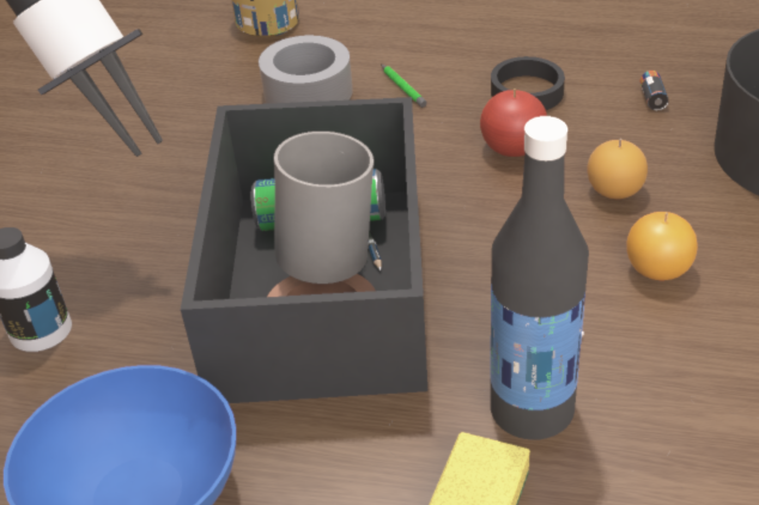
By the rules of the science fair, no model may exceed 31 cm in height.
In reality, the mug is 9 cm wide.
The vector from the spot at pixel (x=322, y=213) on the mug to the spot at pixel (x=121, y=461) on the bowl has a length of 27 cm.
